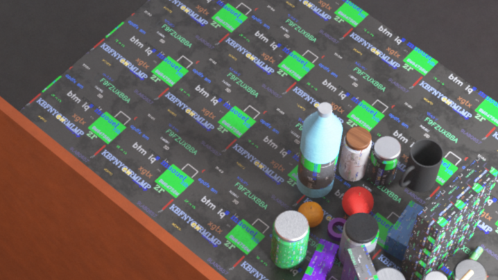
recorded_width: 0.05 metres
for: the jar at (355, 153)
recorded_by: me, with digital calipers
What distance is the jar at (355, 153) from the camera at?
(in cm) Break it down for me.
Actual size = 5.0 cm (given)
Endpoints: (342, 151), (368, 156)
Size in pixels = √((368 - 342)² + (156 - 151)²) = 26 px
Focal length ≈ 1120 px
Depth = focal length · actual size / size in pixels = 1120 · 5.0 / 26 = 215.4 cm
